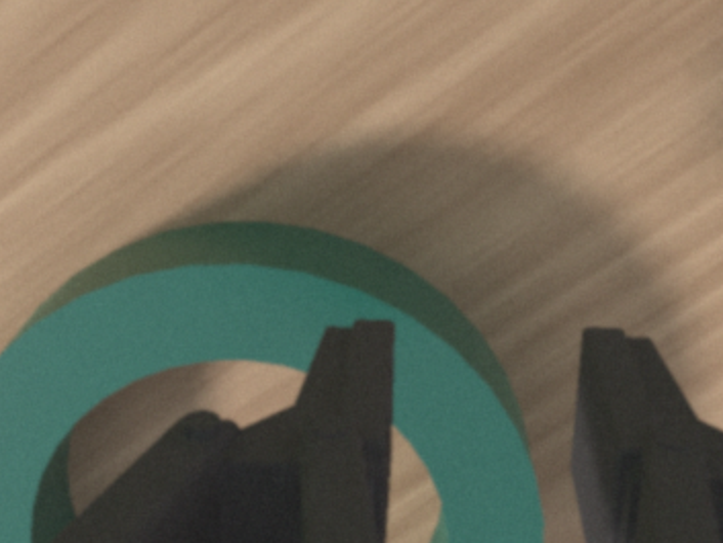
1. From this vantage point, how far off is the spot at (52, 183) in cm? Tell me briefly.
The depth is 21.2 cm.
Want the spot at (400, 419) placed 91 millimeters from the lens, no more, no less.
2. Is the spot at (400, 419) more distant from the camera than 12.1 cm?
Yep
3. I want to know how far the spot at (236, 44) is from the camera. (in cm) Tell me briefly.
Estimated at 20.2 cm.
